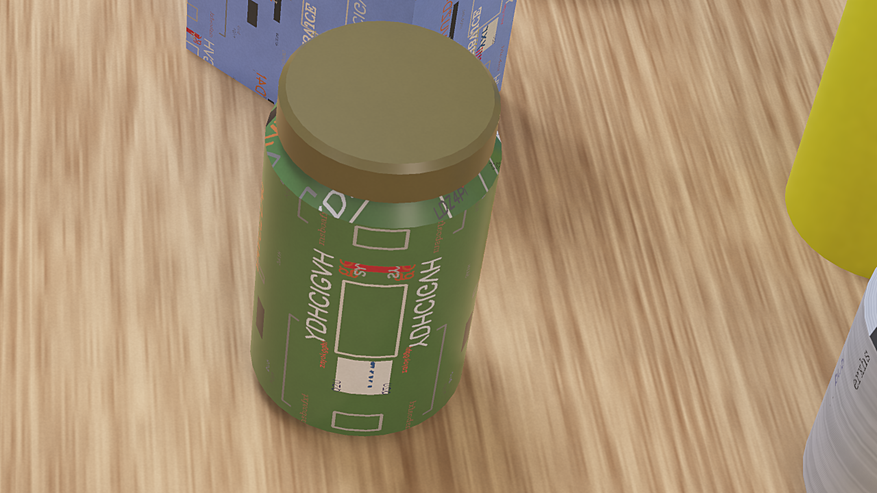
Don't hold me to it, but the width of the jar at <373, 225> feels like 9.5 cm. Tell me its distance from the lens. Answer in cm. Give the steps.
True size ≈ 6.5 cm
Endpoints: (259, 220), (486, 236)
Size in pixels = √((486 − 259)² + (236 − 220)²) = 228 px
Focal length ≈ 2080 px
Depth = focal length × true size / size in pixels = 2080 × 6.5 / 228 = 59.3 cm
